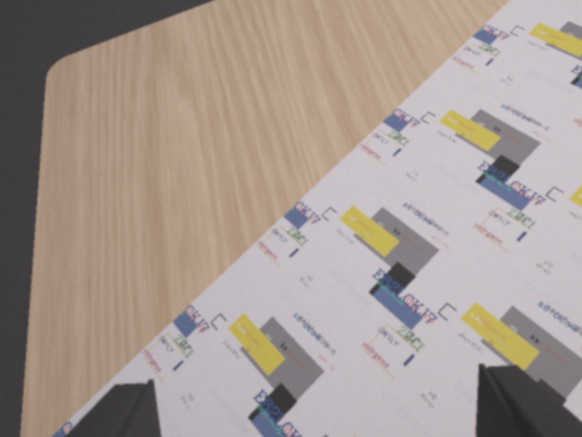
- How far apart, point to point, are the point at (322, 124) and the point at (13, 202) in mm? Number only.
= 133
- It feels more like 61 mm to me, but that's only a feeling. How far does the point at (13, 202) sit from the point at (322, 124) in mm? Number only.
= 133
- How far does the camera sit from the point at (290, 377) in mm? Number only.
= 152
